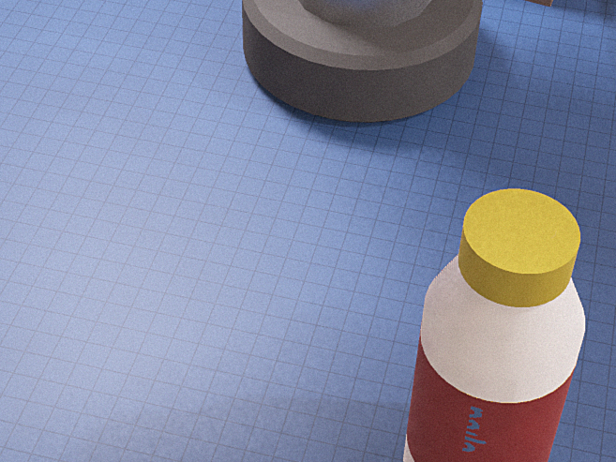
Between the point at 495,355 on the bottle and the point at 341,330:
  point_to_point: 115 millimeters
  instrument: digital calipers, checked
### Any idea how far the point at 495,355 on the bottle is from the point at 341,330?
115 millimeters.

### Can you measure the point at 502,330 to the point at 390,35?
201 millimeters.

